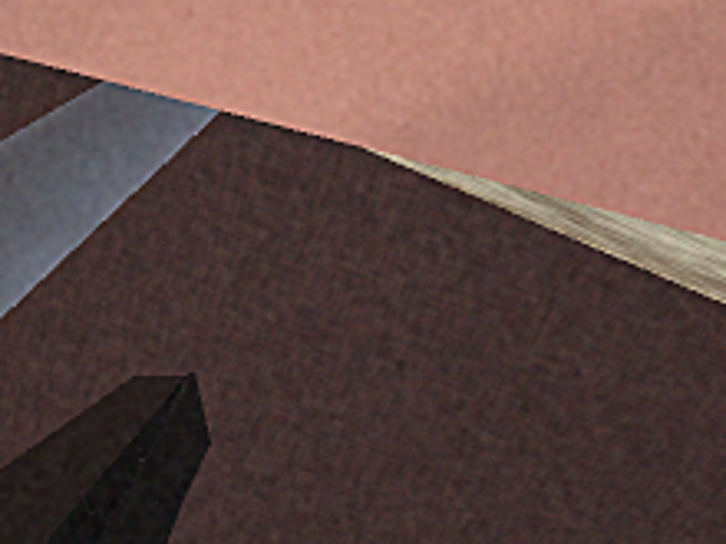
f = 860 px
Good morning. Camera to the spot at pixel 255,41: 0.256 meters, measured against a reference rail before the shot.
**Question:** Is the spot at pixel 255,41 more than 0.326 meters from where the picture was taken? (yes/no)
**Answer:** No

